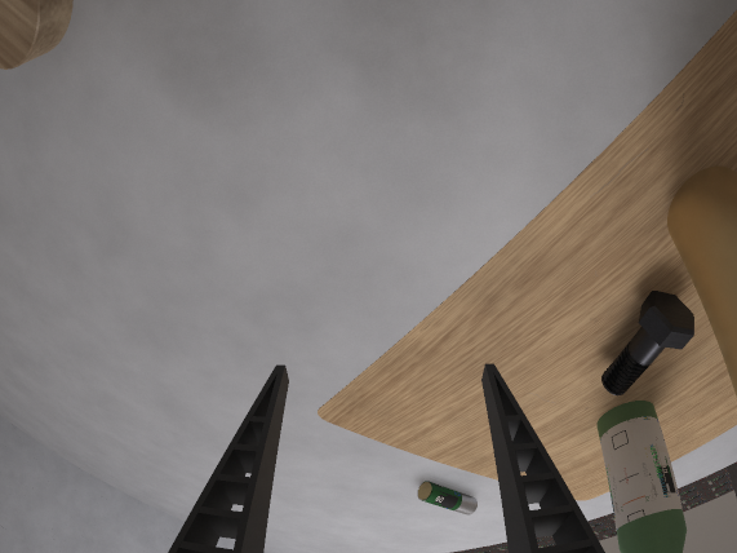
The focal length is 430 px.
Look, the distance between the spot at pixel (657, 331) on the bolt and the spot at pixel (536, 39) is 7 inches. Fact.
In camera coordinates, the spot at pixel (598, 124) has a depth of 7 inches.
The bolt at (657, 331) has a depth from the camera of 8 inches.
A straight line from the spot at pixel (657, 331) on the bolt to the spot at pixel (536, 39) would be 7 inches long.
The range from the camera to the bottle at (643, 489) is 10 inches.
